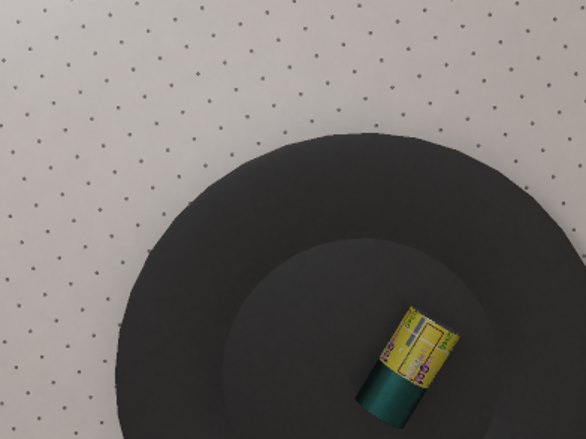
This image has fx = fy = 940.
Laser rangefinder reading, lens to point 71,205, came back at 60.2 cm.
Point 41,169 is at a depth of 60 cm.
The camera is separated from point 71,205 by 60.2 cm.
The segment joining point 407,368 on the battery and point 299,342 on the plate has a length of 7.4 cm.
